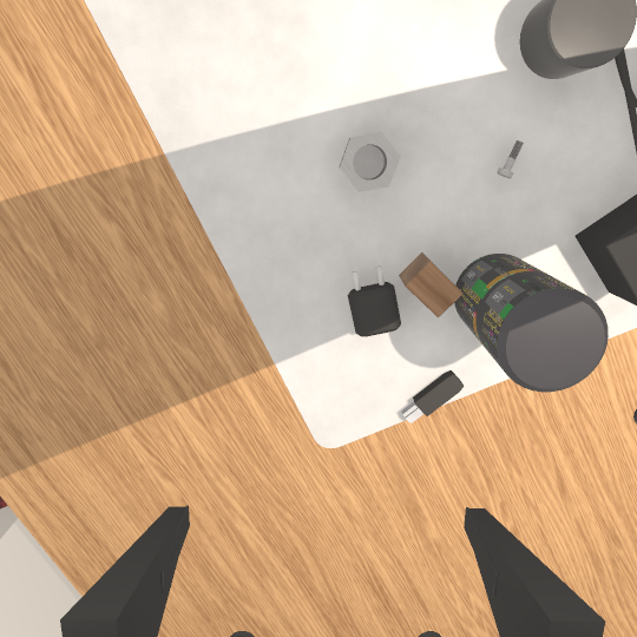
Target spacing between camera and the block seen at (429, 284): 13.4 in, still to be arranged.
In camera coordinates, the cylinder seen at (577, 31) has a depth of 12.9 in.
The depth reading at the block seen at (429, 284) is 15.3 in.
